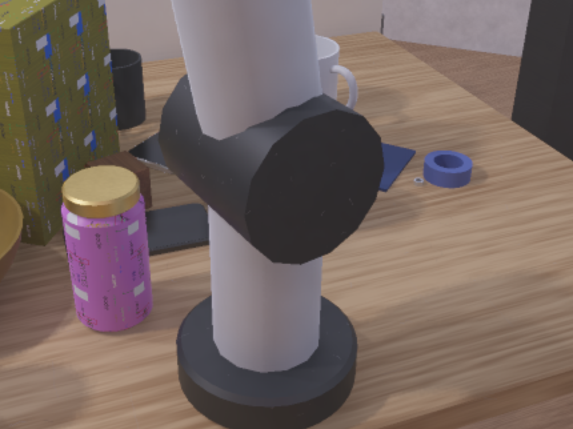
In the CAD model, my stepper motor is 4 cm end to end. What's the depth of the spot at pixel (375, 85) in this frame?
107.8 cm
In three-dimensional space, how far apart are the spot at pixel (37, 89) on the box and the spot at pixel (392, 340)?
37.6 cm
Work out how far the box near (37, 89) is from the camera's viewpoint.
68.3 cm
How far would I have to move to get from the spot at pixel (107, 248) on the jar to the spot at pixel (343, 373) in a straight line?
19.8 cm
